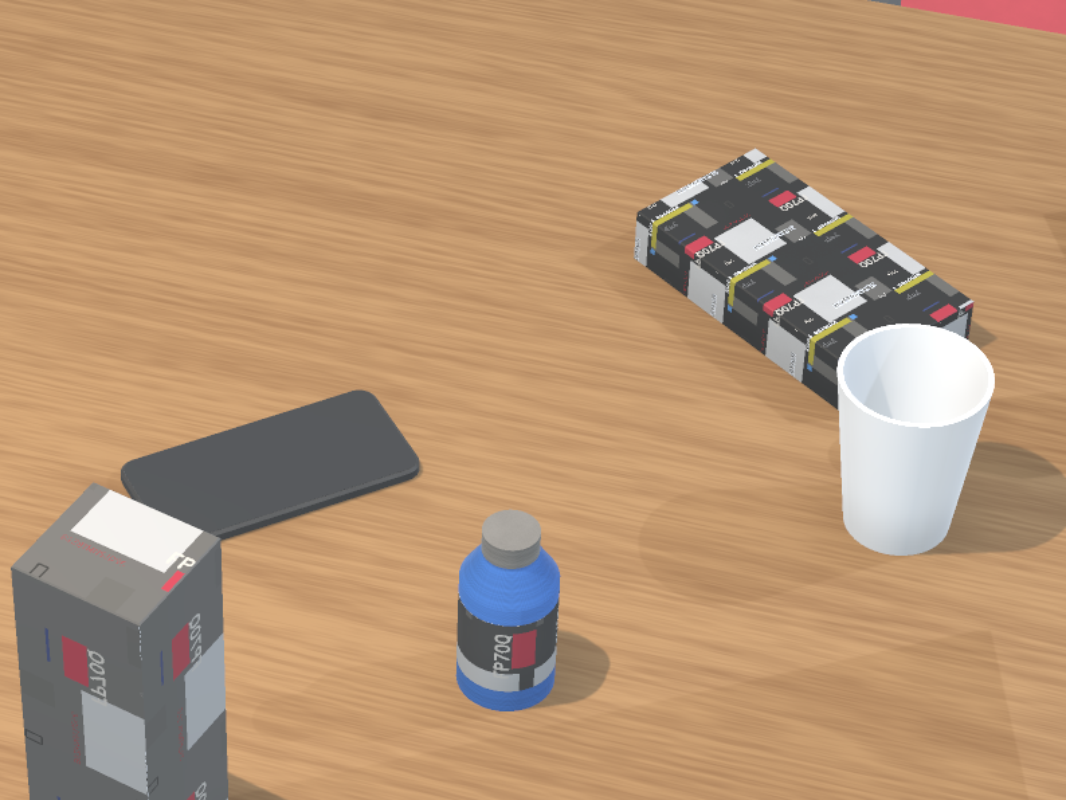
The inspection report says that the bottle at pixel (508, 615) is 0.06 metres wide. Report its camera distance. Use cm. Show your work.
Actual size = 6.0 cm (from the question)
Edge pixels: (457, 609), (557, 612)
Apparent size = sqrt((557 - 457)**2 + (612 - 609)**2) = 100 px
Focal length ~ 3940 px
Distance = focal length * actual size / apparent size = 3940 * 6.0 / 100 = 236.4 cm
